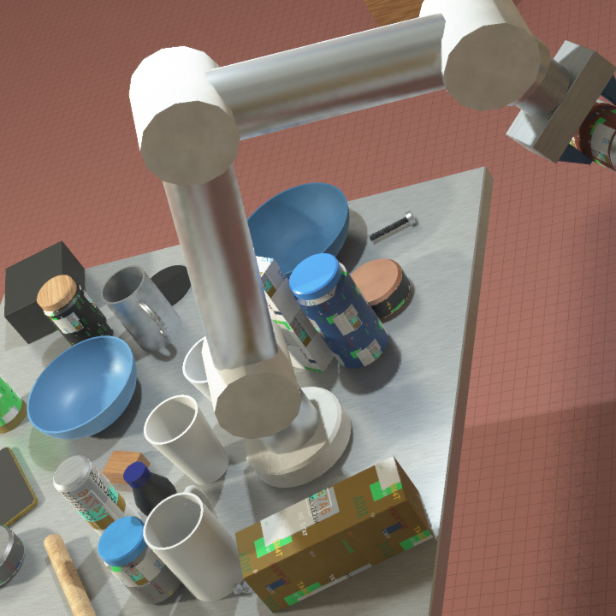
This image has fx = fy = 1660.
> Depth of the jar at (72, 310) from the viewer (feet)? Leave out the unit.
7.7
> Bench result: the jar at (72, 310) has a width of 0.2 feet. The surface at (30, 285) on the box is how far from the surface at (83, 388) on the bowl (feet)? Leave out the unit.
0.7
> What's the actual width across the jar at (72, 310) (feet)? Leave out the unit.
0.2
